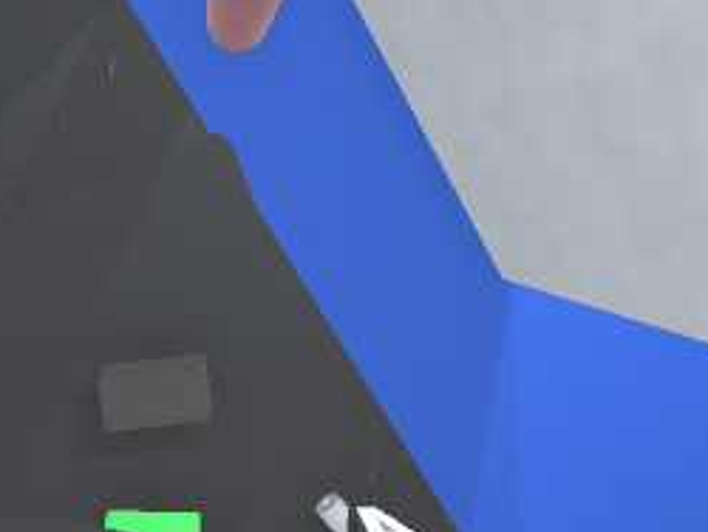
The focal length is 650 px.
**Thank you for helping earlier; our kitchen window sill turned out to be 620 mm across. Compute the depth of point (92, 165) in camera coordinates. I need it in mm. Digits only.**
373

